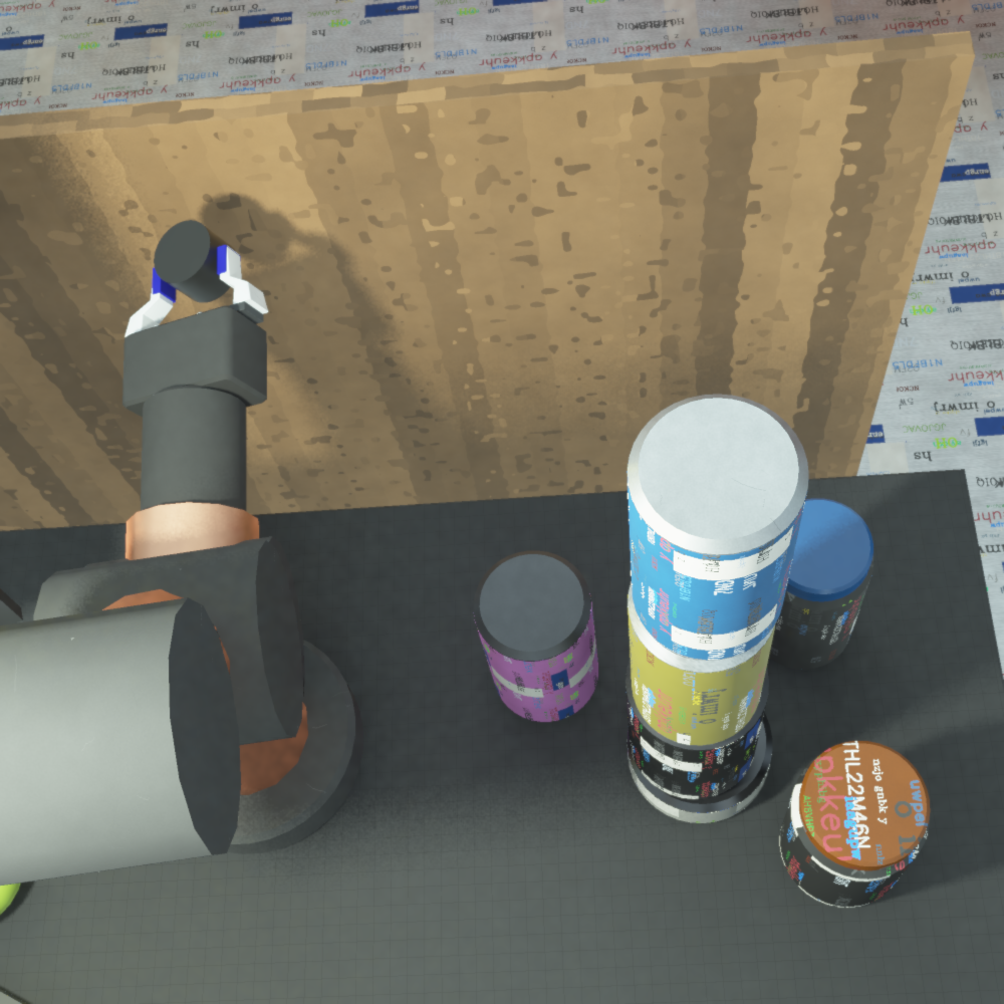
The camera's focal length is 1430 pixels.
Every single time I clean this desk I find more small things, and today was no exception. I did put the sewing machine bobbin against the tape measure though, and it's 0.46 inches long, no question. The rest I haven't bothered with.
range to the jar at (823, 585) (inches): 30.6
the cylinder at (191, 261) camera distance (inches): 35.9
